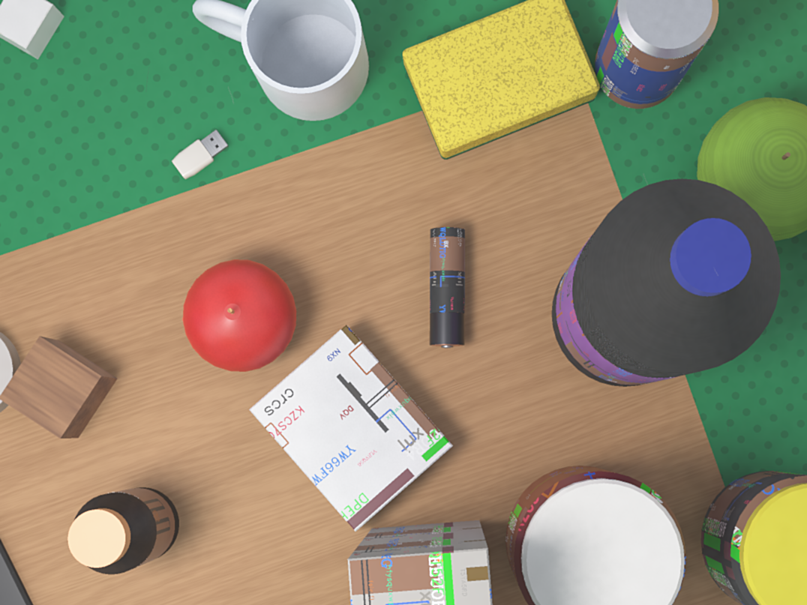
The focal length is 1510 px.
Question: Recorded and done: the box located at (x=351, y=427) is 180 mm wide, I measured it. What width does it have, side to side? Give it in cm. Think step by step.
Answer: Actual size = 18.0 cm (from the question)
There's nothing to calculate: the width is 18.0 cm.
